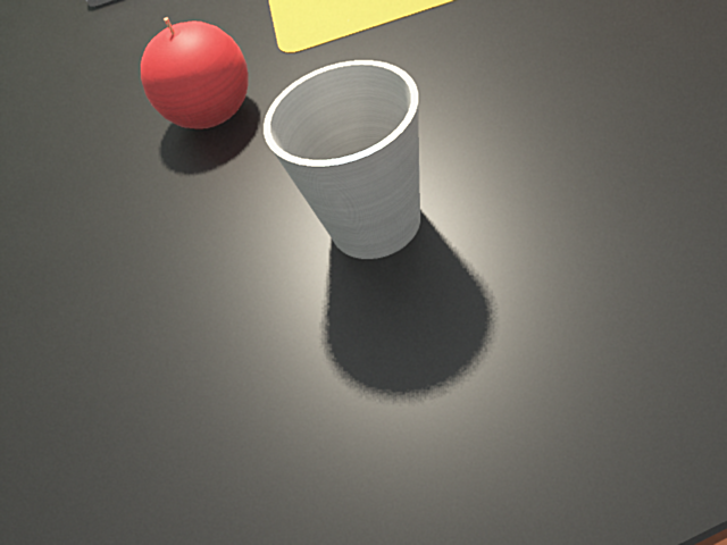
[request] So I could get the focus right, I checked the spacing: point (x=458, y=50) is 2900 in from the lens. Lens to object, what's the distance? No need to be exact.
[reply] Roughly 16 in. The 2900 in figure must have the wrong number or unit.
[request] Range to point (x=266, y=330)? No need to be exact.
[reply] 12 in.
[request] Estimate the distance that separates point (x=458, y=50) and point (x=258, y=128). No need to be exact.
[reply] approx 6 in
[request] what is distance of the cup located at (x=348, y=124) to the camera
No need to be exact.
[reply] About 13 in from the camera.
